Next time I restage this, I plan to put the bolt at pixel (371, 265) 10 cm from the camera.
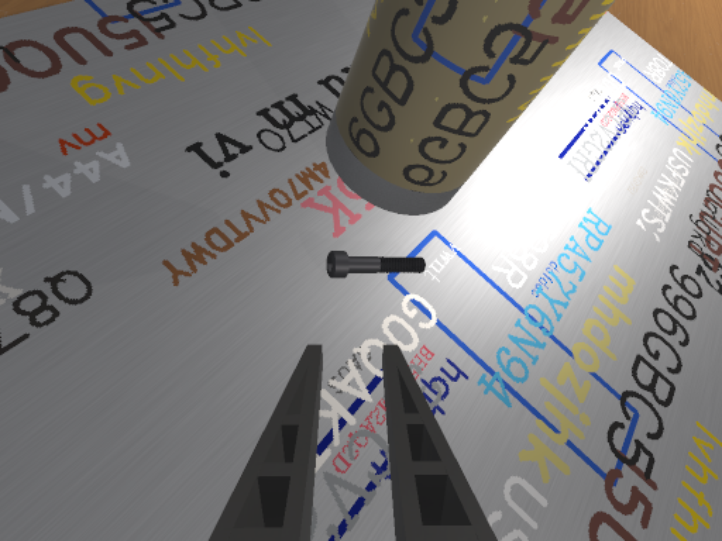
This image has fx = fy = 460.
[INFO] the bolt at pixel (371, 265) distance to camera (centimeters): 15.8
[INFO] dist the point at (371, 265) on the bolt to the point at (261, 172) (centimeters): 5.5
